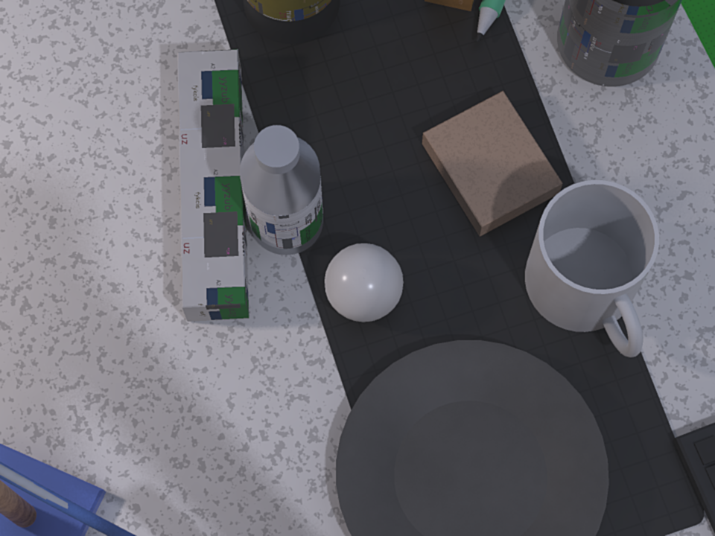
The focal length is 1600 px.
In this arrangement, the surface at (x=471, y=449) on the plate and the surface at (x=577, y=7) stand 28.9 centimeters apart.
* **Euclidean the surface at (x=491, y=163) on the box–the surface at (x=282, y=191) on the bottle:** 16.5 centimeters.
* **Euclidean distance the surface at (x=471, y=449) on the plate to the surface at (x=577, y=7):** 28.9 centimeters.
